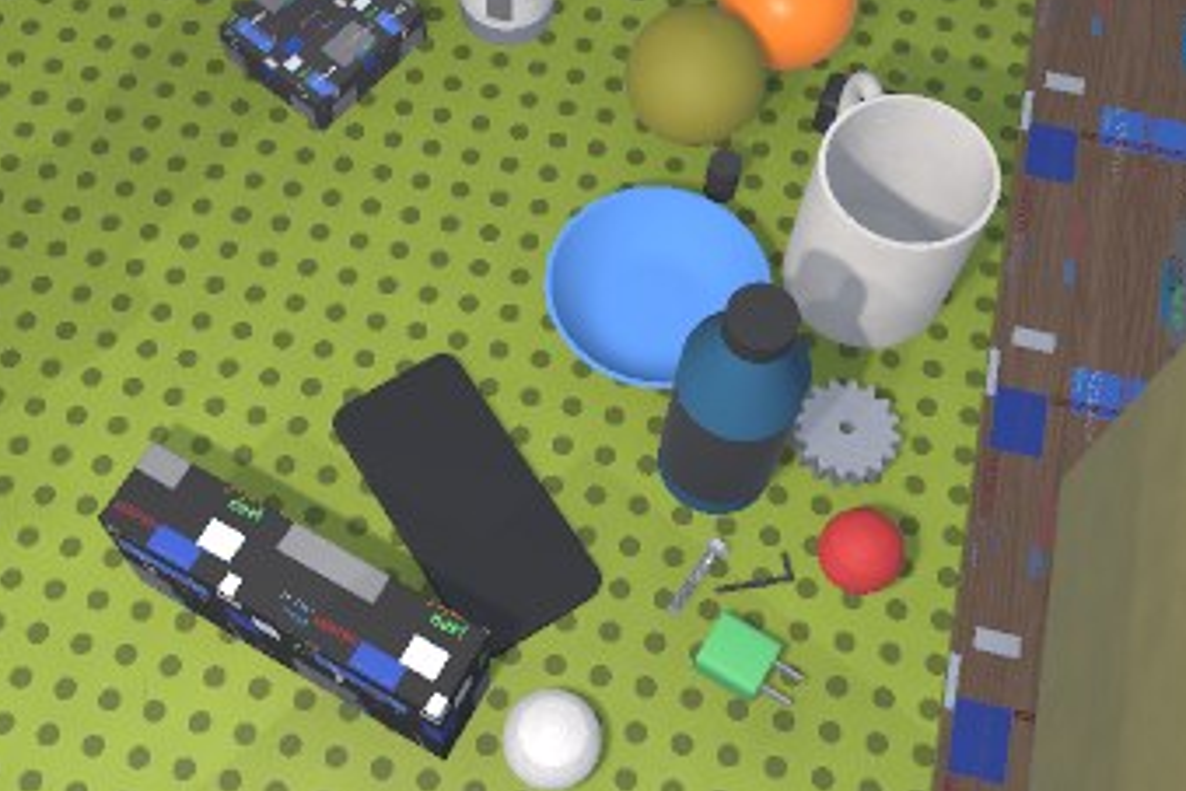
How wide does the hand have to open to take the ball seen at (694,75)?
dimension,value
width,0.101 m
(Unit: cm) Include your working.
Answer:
True size = 10.1 cm (from the question)
No estimate is needed, so the answer is 10.1 cm.
